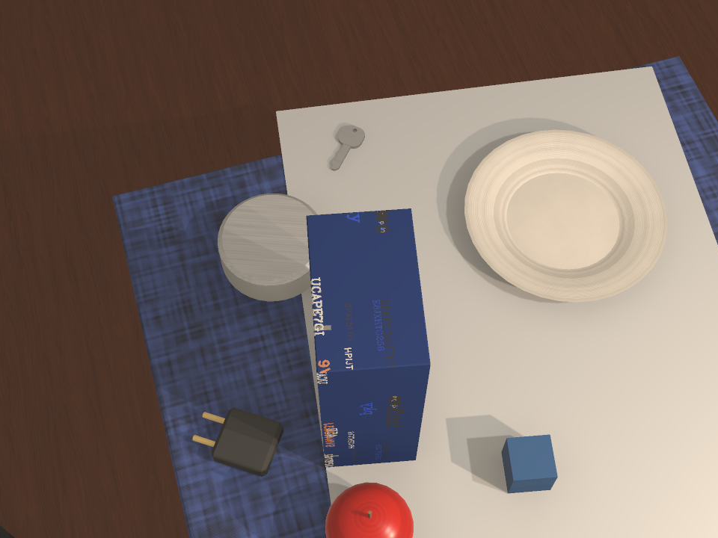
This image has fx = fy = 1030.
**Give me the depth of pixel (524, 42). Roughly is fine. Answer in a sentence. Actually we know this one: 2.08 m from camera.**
Seen from the camera, pixel (524, 42) lies at a depth of 2.08 m.

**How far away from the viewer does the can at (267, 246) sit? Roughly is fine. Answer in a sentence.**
Relative to the camera, the can at (267, 246) sits at a depth of 0.82 m.

